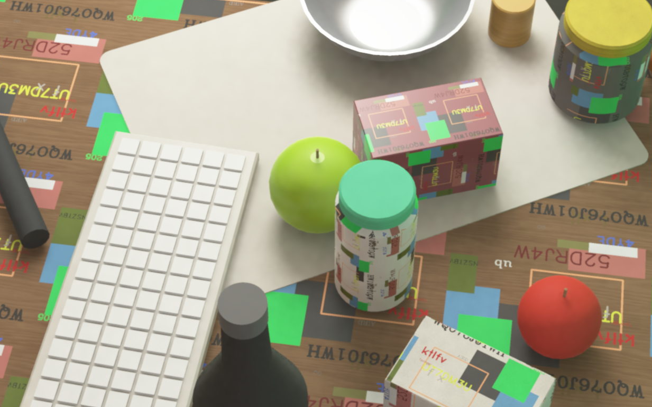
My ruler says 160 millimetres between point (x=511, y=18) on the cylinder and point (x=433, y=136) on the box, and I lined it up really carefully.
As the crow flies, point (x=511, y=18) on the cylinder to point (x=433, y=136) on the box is 160 millimetres.
